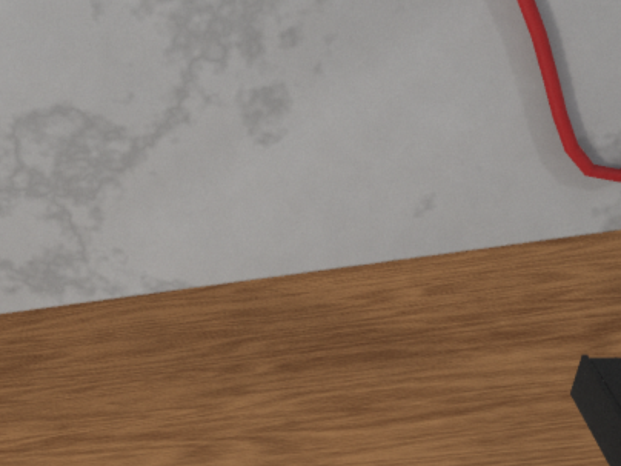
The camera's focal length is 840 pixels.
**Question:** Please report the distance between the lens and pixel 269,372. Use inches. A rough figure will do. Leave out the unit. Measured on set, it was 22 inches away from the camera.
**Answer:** 22

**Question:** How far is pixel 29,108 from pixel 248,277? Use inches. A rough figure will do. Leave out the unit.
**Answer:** 3

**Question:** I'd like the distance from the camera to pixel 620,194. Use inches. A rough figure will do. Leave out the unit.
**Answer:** 9

